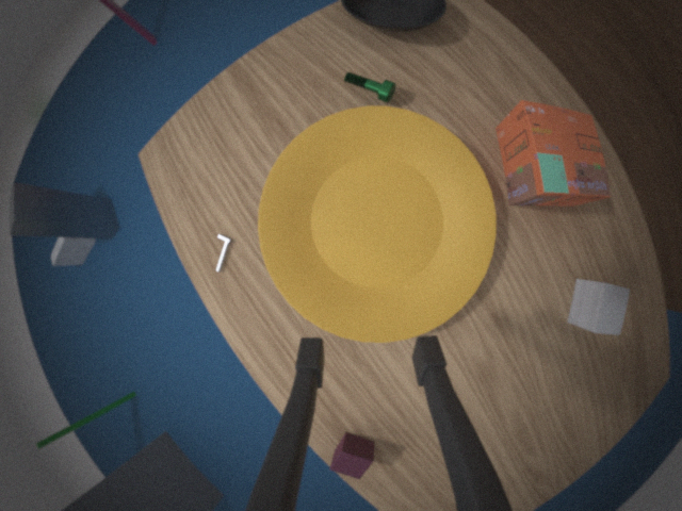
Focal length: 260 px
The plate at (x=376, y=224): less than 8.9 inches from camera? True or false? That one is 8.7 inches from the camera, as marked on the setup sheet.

True

